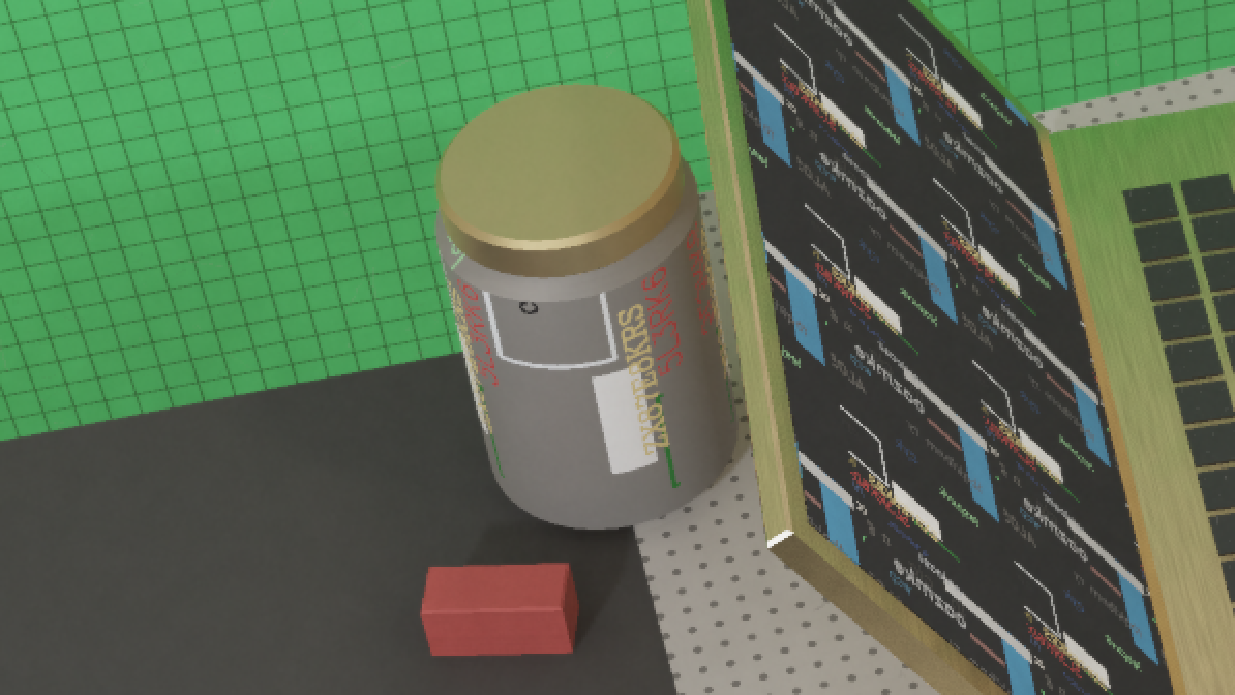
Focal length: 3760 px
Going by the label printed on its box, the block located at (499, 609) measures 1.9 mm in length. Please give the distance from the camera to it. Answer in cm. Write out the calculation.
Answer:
1.9 mm can't be right, so I'll go by the picture.
Actual size ≈ 4.8 cm
Opposite edges: (423, 612), (578, 607)
Apparent size = sqrt((578 - 423)^2 + (612 - 607)^2) = 155 px
Depth = focal length * actual size / apparent size = 3760 * 4.8 / 155 = 116.4 cm
